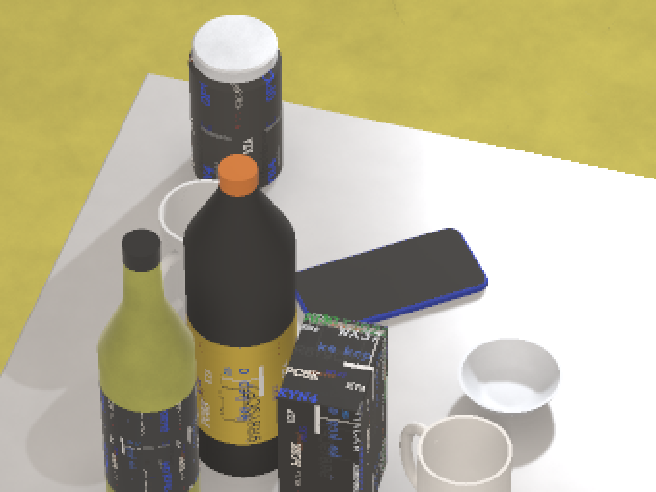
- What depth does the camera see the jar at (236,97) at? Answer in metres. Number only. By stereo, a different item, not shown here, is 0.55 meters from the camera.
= 3.71
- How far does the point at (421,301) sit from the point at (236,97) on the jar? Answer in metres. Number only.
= 0.23
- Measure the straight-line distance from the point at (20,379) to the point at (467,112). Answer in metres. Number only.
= 1.5
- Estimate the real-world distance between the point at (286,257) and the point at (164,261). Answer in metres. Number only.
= 0.23
